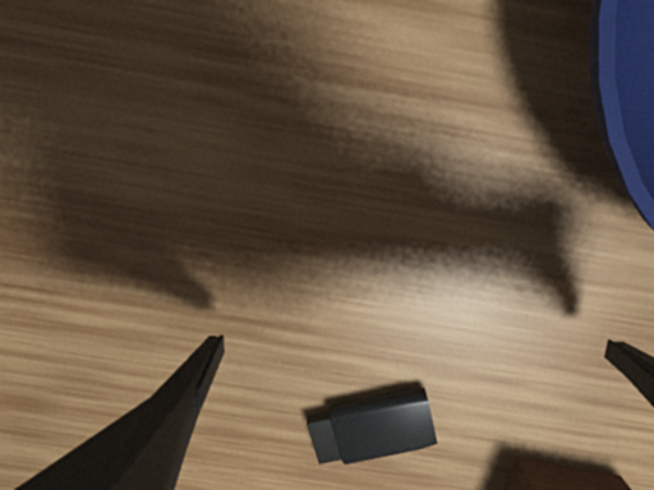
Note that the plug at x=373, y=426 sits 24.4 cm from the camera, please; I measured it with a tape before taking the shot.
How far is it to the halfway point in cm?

12.2 cm

